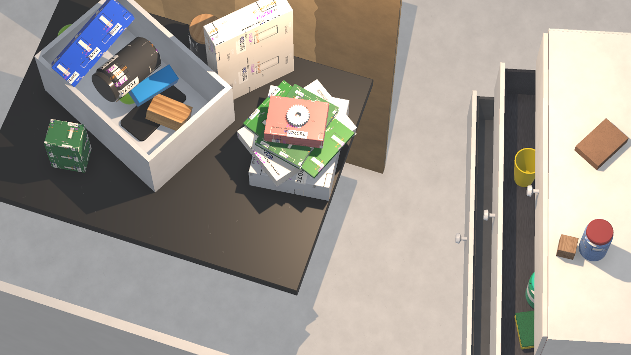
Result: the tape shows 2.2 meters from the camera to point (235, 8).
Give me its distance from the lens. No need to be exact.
2.2 meters

